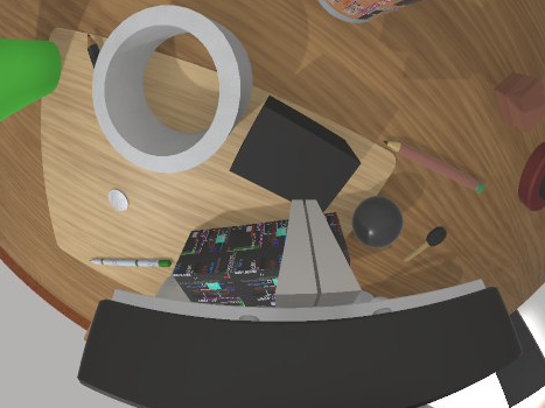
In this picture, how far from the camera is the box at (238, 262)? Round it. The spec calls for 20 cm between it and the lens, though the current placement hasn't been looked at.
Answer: Roughly 18 cm from the viewpoint.
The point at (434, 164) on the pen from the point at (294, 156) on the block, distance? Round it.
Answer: I get 13 cm.
